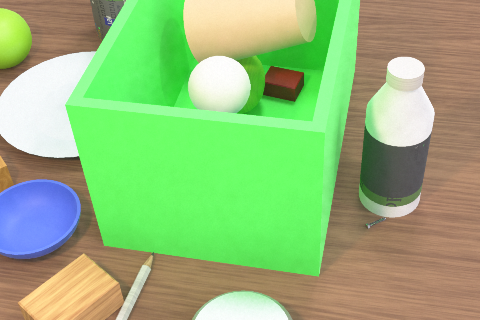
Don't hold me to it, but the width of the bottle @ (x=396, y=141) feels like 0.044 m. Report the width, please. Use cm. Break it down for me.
Distance from the camera ≈ 64.3 cm
Endpoints: (364, 131), (429, 142)
Size in pixels = √((429 − 364)² + (142 − 131)²) = 66 px
Focal length ≈ 740 px
Physical size = distance from the camera × size in pixels ÷ focal length = 64.3 × 66 ÷ 740 = 5.7 cm
